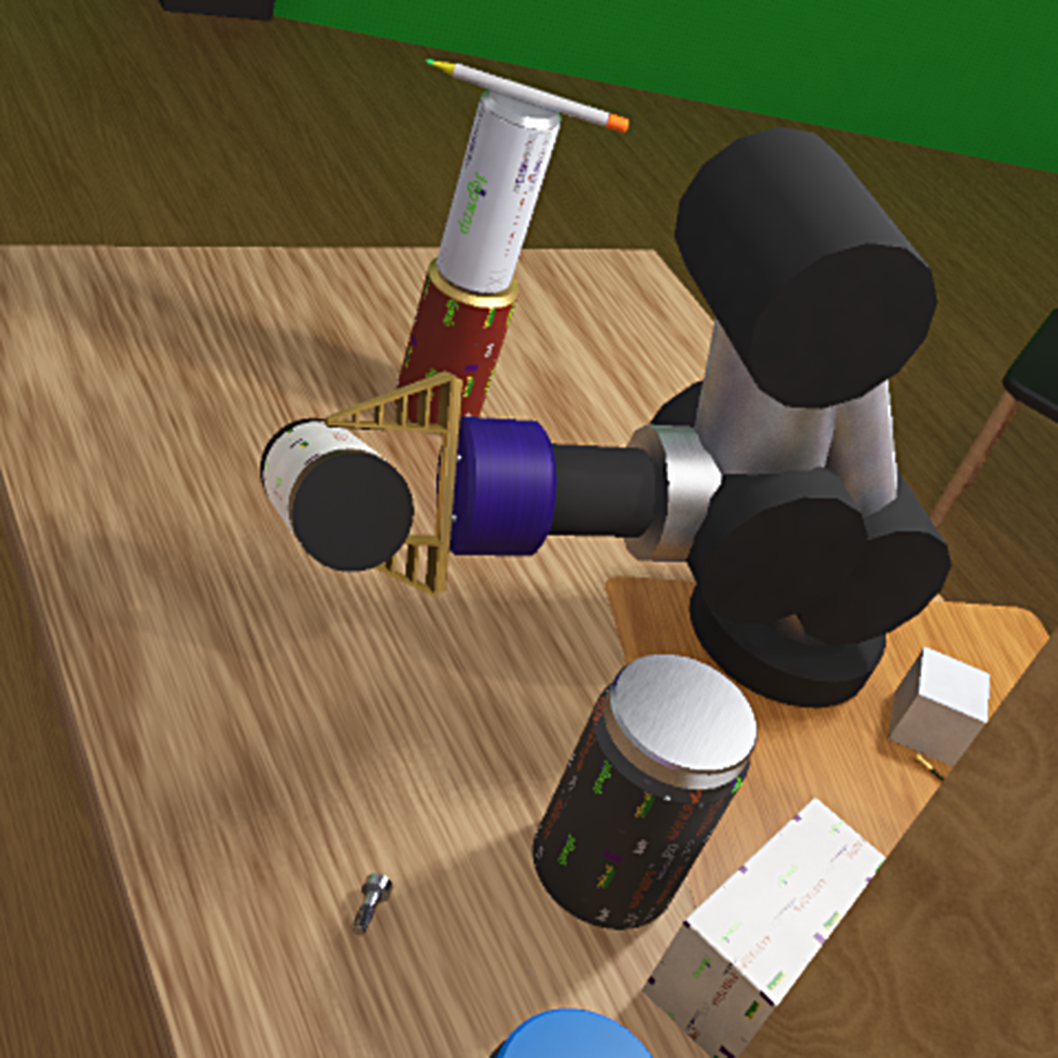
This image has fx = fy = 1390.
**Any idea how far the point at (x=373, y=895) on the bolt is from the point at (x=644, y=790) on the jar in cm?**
15.5

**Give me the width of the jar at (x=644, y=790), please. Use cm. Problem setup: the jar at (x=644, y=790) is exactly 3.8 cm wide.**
3.8

